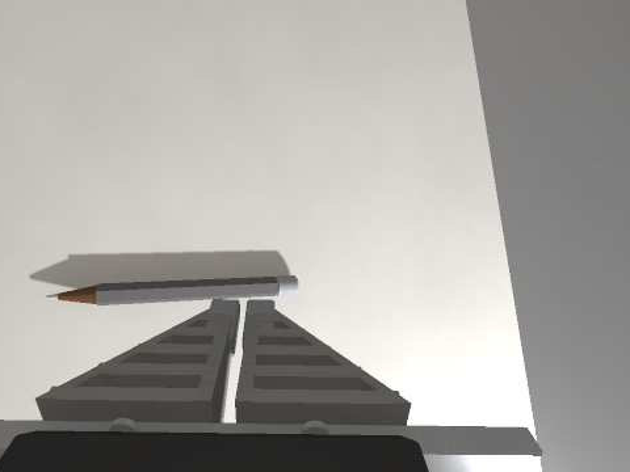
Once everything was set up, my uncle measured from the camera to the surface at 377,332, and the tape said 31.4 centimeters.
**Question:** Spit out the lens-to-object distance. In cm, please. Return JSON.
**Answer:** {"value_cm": 31.4}

